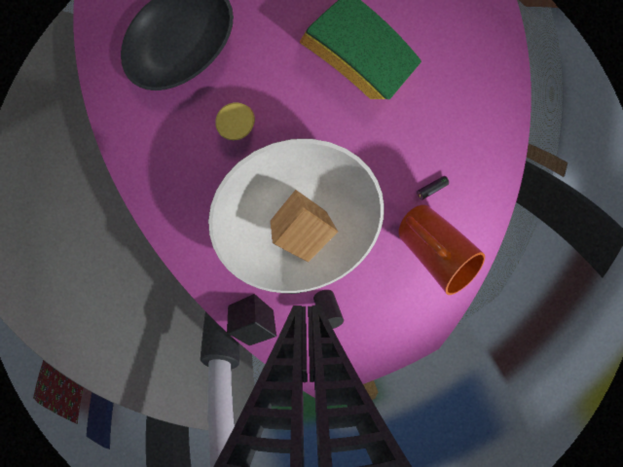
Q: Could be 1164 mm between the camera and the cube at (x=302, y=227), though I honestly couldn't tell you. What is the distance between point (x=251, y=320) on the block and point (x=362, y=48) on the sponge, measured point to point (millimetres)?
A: 315 mm
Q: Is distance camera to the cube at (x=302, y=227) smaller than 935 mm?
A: Yes
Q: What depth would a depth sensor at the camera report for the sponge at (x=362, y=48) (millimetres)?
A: 114 mm
